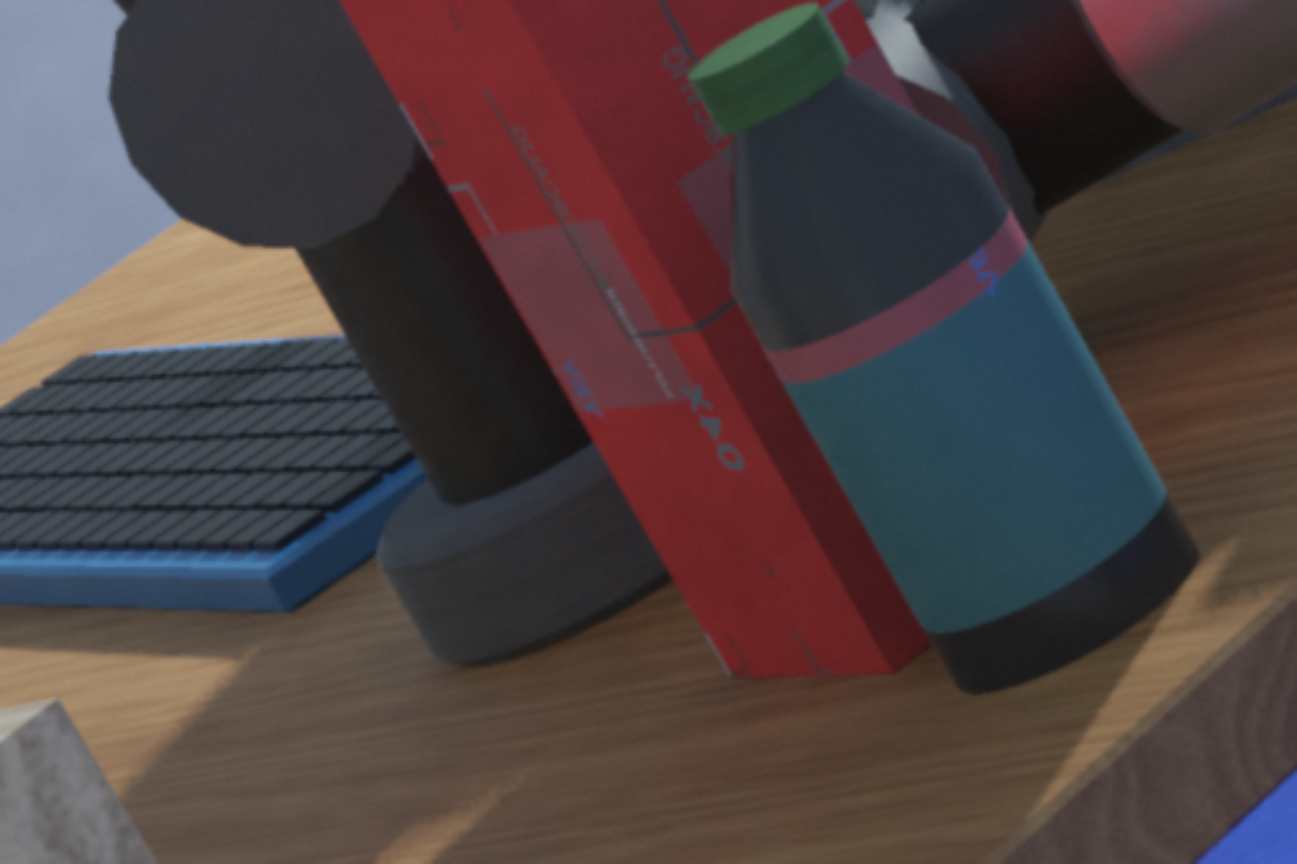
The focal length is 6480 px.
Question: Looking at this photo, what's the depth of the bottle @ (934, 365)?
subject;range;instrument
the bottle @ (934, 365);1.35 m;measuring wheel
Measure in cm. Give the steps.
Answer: Depth ≈ 135.0 cm (your figure)
There's nothing to calculate: the depth is 135.0 cm.
